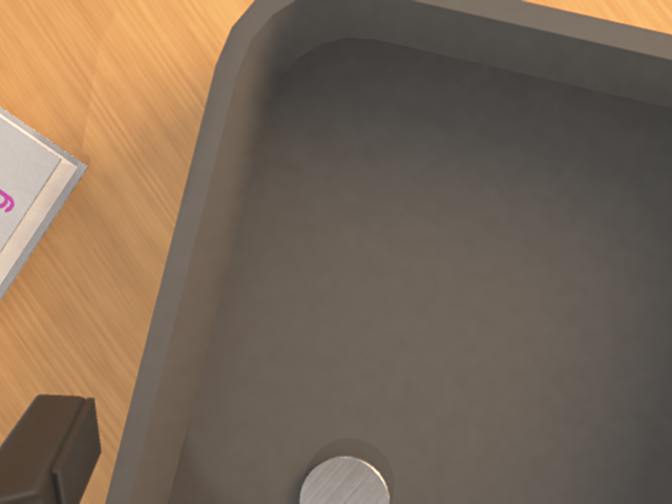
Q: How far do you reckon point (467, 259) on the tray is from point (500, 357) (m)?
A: Just about 0.024 m.
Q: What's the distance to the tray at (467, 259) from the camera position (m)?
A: 0.188 m or so.
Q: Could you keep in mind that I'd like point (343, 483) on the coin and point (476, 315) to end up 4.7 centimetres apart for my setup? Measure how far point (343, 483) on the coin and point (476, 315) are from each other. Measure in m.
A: 0.05 m
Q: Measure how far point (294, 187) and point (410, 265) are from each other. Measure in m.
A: That's roughly 0.033 m.
